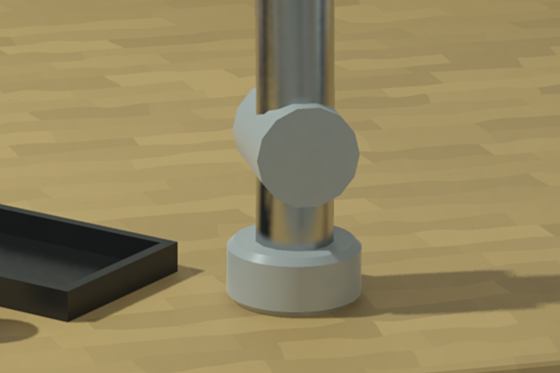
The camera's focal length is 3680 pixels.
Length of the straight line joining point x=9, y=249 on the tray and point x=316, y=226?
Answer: 0.21 meters
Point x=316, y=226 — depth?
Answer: 2.09 meters
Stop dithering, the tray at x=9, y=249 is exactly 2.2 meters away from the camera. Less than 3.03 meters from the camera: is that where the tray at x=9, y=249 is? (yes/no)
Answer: yes
